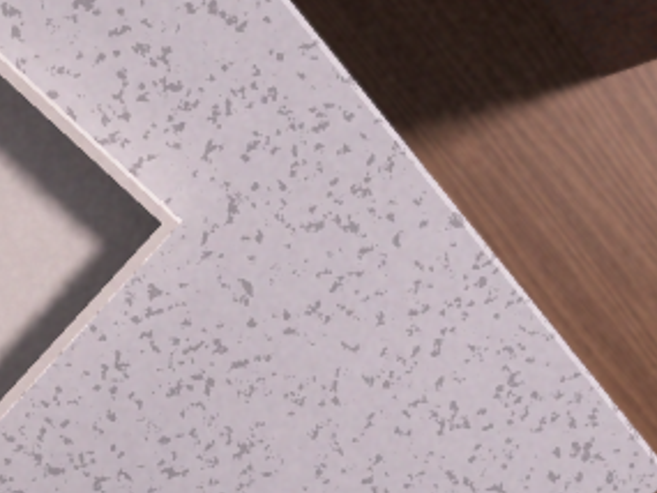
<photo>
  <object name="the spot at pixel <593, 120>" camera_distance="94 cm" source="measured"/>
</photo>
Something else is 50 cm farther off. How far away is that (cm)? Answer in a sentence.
That comes to 144 cm.
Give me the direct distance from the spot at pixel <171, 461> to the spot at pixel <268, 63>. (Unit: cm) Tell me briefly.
Straight line: 11.1 cm.
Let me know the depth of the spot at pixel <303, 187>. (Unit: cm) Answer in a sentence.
The camera is 22.9 cm from the spot at pixel <303, 187>.
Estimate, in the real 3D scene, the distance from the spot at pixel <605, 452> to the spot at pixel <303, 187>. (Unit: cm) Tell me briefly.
Straight line: 11.4 cm.
